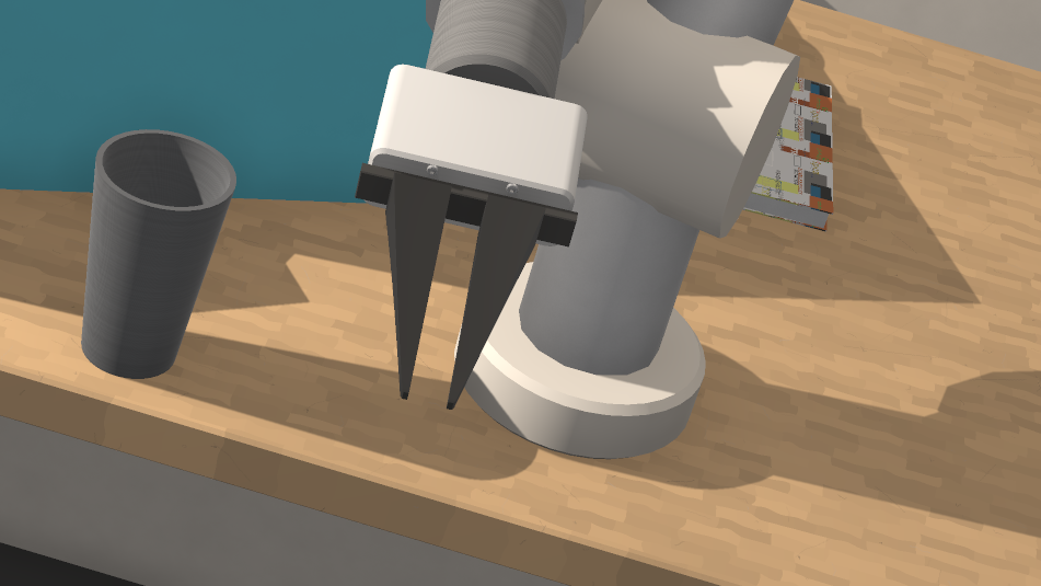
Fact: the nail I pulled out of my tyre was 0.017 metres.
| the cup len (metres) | 0.12 |
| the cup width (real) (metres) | 0.06 |
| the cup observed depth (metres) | 1.23 |
